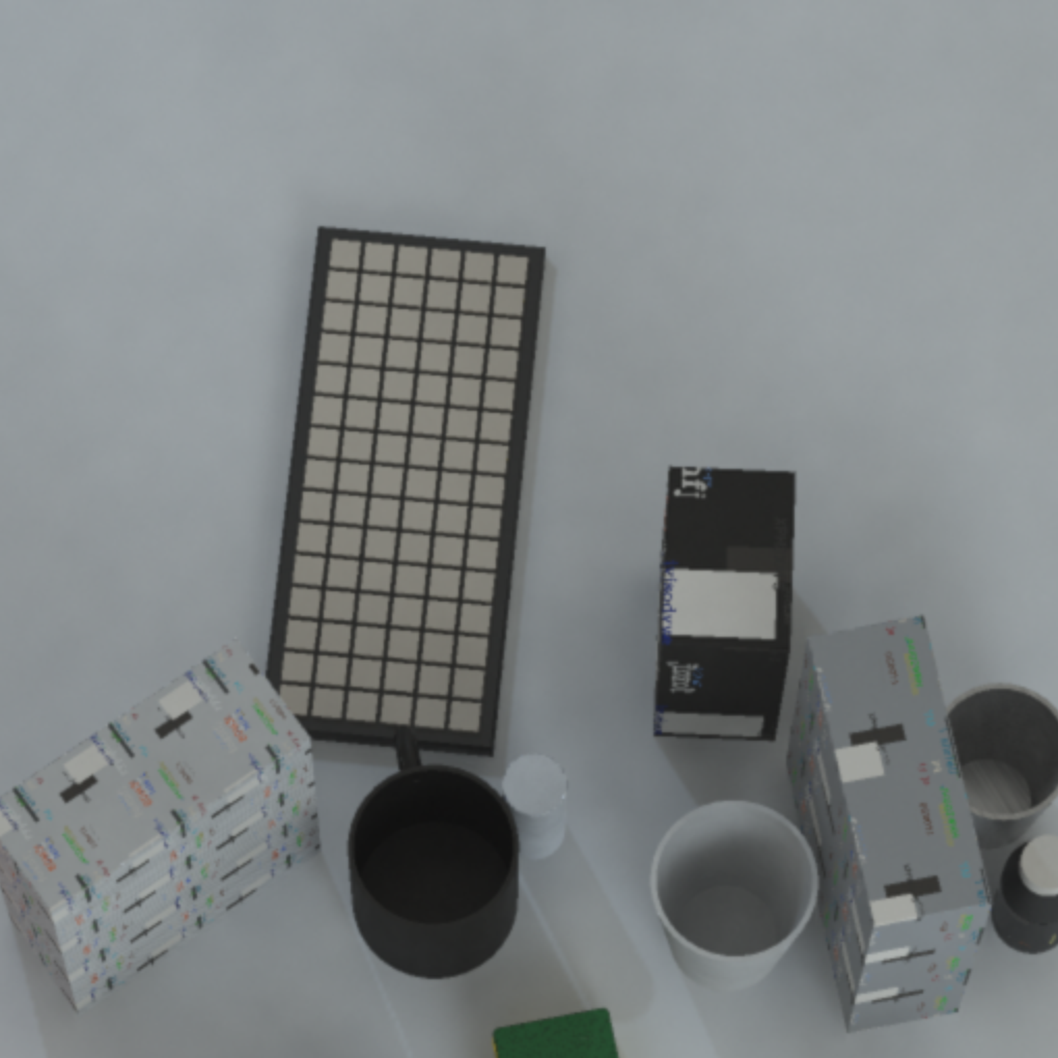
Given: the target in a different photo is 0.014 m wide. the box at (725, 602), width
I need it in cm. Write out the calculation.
Distance ≈ 299.8 cm
Edge pixels: (658, 600), (791, 606)
Apparent span = √((791 - 658)² + (606 - 600)²) = 133 px
Focal length ≈ 5680 px
Actual span = distance × apparent span / focal length = 299.8 × 133 / 5680 = 7.0 cm
